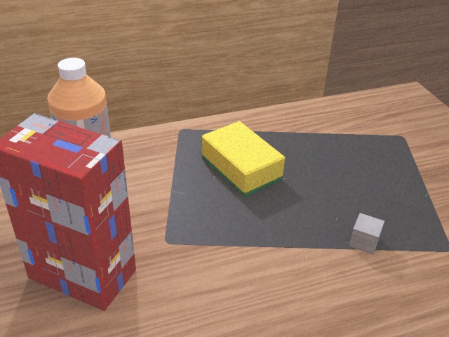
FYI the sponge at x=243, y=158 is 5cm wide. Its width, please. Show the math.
Physical span ≈ 5.0 cm (given)
There's nothing to calculate: the width is 5.0 cm.
